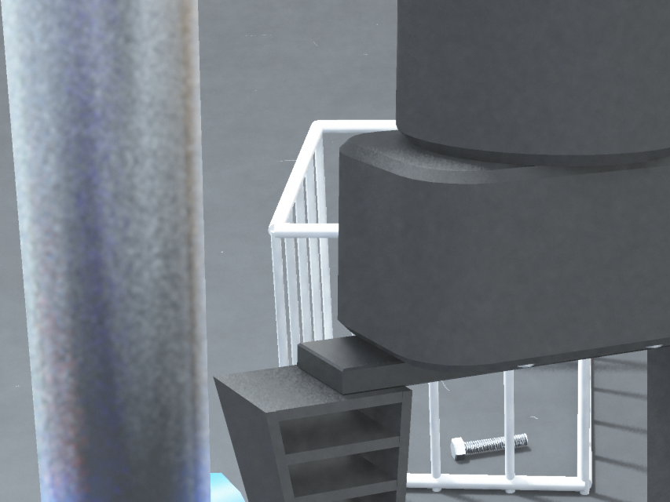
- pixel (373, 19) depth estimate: 216.7cm
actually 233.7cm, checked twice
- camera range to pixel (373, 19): 233.7cm
